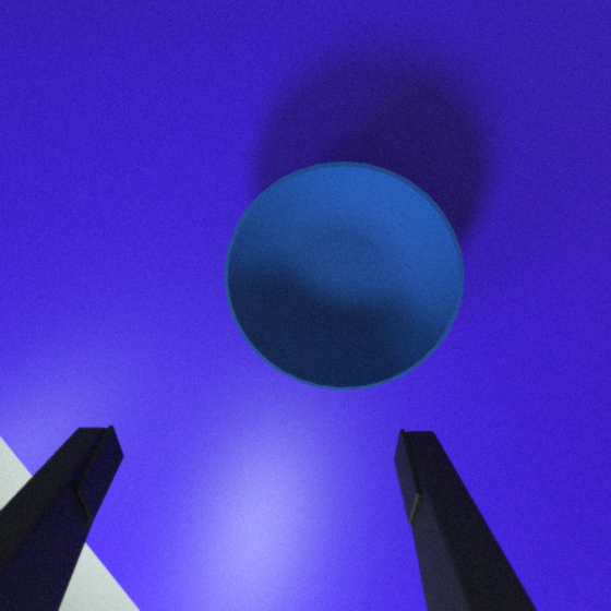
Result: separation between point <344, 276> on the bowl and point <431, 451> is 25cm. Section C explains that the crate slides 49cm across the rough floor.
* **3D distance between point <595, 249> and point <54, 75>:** 45cm
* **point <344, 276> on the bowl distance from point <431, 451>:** 25cm
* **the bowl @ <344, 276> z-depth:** 32.7cm
